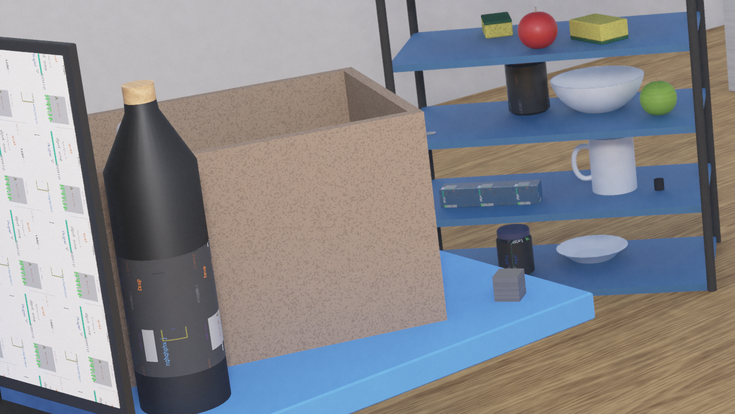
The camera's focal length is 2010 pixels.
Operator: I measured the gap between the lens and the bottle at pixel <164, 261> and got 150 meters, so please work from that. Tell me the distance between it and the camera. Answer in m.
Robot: 150 meters can't be right. It looks like about 1.85 meters.
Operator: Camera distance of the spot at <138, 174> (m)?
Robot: Roughly 1.83 meters.
